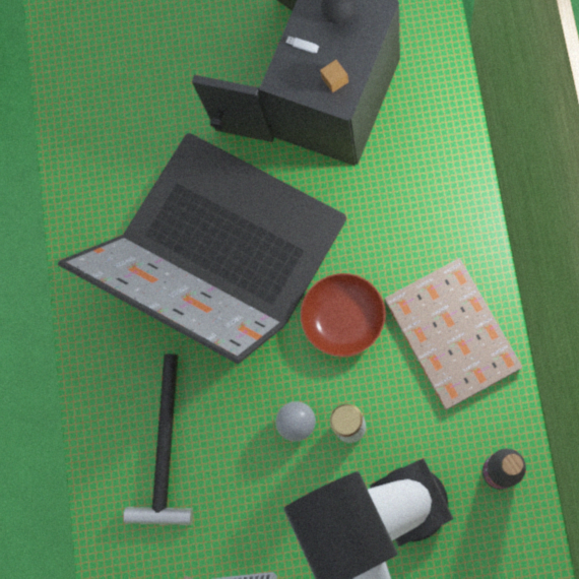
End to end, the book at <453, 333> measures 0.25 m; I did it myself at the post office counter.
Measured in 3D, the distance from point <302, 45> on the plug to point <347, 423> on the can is 0.7 m.
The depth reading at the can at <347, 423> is 1.92 m.
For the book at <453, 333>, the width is 0.17 m.
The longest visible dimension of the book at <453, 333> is 0.25 m.
